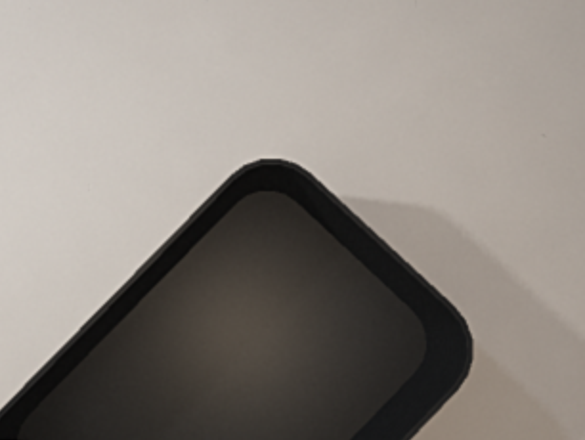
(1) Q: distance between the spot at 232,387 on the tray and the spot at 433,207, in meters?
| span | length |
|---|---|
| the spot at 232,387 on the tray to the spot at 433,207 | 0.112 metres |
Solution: You said it's 0.112 metres.
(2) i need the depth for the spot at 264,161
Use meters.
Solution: It's 0.172 metres away.
